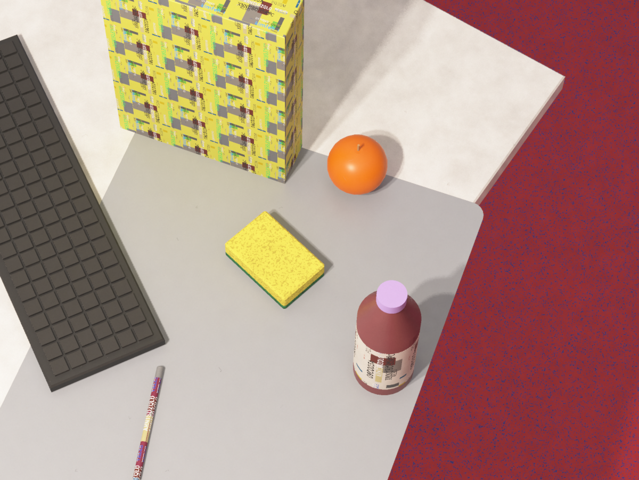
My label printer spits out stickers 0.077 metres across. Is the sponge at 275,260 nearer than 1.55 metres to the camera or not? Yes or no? No.
